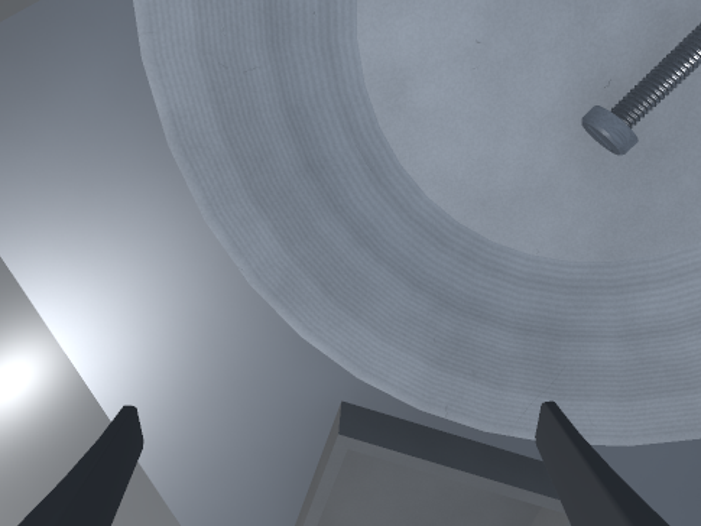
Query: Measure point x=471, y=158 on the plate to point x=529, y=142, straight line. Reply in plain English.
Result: The vector from point x=471, y=158 on the plate to point x=529, y=142 has a length of 1.7 centimeters.
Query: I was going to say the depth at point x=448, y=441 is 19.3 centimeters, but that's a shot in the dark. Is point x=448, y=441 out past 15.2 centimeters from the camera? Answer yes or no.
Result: Yes
